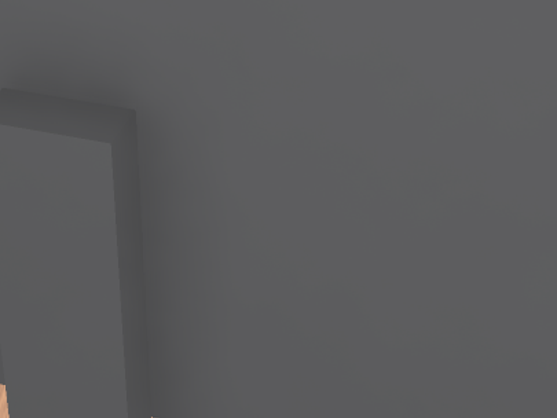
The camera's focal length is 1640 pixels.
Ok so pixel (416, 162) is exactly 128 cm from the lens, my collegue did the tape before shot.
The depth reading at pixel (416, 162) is 128 cm.
